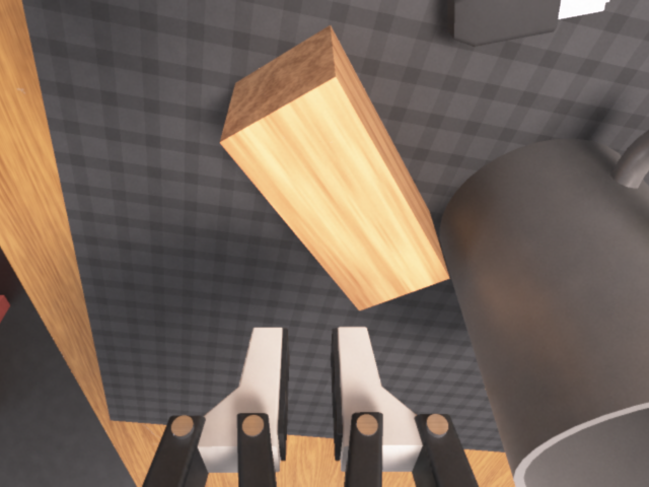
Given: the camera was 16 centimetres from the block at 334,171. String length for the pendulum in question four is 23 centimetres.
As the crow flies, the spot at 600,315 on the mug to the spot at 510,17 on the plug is 10.1 centimetres.
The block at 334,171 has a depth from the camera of 16 centimetres.
